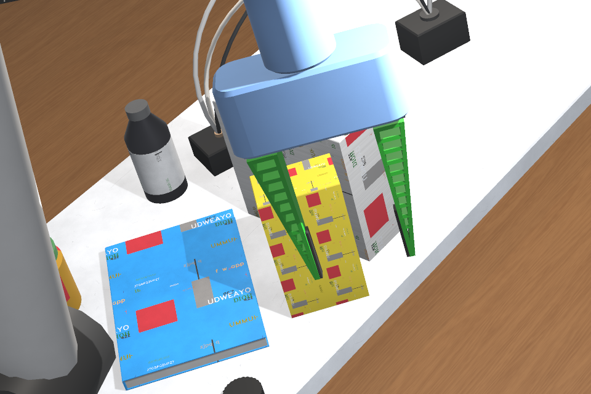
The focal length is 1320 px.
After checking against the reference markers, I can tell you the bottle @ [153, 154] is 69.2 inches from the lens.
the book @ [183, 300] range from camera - 63.7 inches
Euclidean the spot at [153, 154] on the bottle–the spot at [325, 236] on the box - 13.8 inches
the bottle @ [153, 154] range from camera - 69.2 inches
